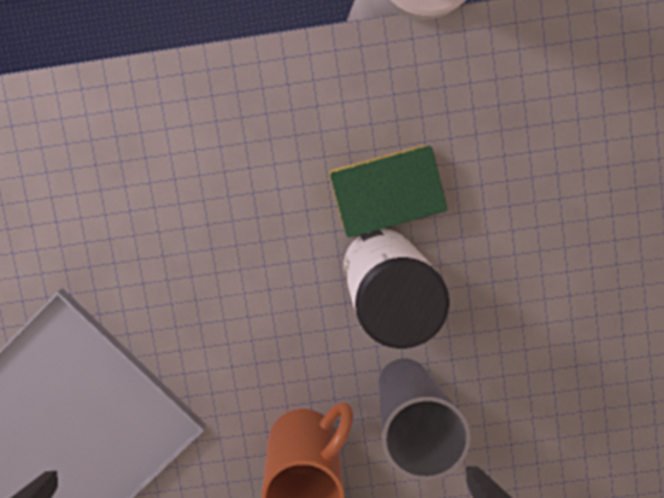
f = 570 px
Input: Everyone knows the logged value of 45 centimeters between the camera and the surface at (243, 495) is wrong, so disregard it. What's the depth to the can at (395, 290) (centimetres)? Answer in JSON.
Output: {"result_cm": 40}
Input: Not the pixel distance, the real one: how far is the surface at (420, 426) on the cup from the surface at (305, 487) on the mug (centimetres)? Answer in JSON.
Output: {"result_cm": 12}
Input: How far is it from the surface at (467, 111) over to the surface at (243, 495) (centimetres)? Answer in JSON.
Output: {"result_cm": 41}
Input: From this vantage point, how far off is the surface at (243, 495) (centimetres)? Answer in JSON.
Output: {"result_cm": 56}
